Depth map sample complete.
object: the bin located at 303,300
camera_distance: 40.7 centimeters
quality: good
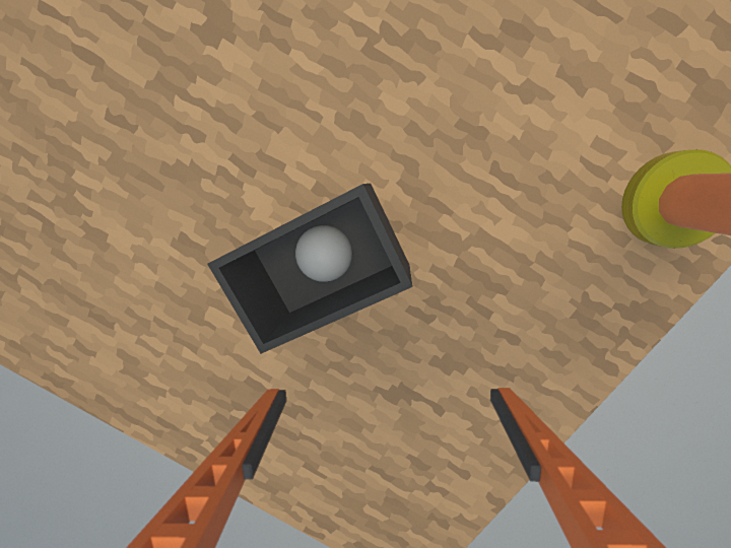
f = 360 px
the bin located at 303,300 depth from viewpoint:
40.7 centimeters
